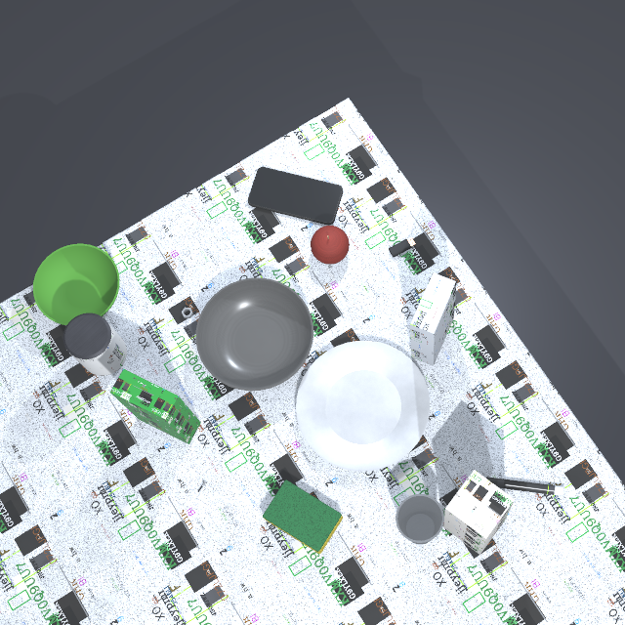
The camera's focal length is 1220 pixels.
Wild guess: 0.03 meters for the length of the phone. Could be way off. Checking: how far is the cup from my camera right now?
1.89 meters
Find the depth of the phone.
2.04 meters
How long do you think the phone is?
0.15 meters
